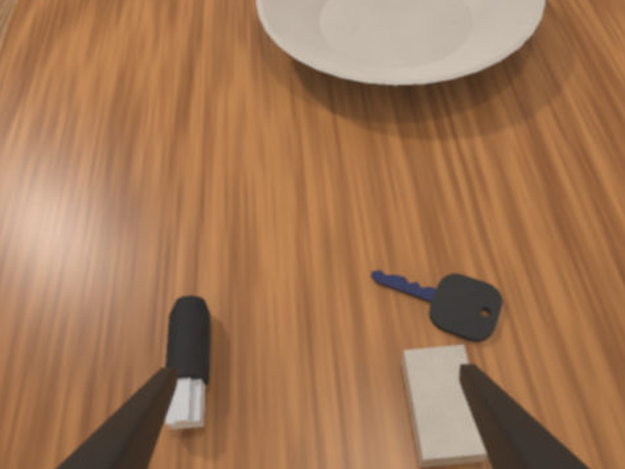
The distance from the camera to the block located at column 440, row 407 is 7.3 in.
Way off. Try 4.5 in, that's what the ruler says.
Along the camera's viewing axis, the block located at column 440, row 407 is 4.5 in out.
